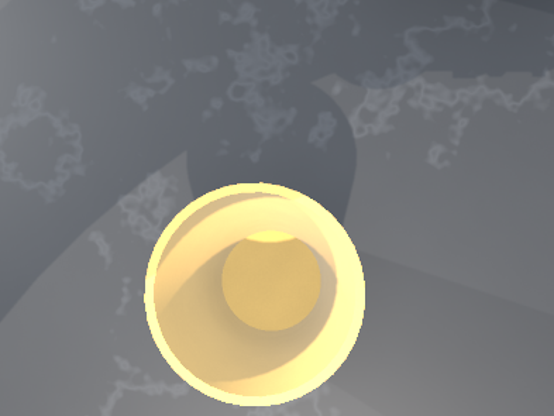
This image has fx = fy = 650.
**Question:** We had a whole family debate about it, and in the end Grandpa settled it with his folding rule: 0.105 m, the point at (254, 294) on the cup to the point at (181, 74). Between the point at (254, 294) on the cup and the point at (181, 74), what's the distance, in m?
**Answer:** 0.105

